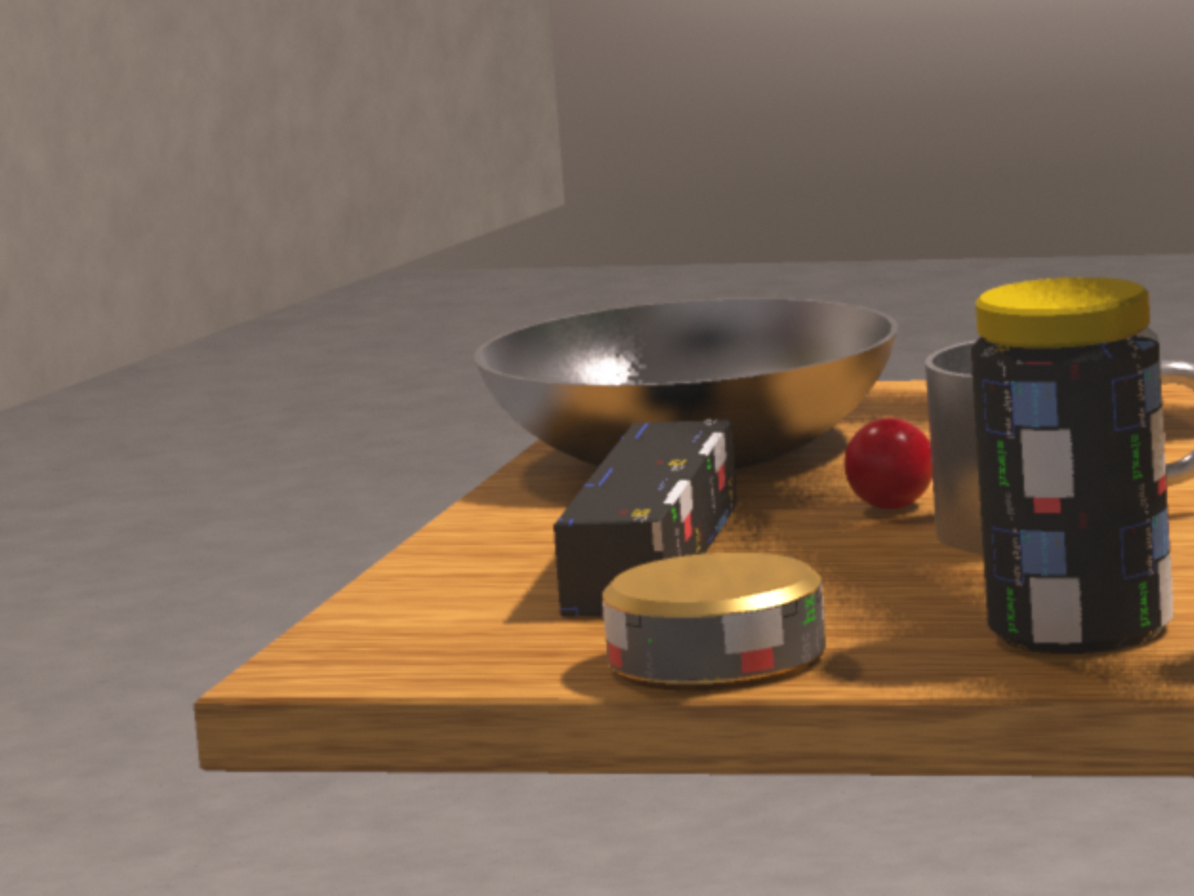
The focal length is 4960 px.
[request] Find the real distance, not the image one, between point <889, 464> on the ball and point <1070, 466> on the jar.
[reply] About 0.27 metres, straight-line.
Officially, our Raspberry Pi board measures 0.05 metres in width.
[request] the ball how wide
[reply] It's about 0.04 metres across.
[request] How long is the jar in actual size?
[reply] It's 0.14 metres long.
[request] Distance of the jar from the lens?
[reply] Depth: 1.89 metres.
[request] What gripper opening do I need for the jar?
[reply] I'd say 0.07 metres.
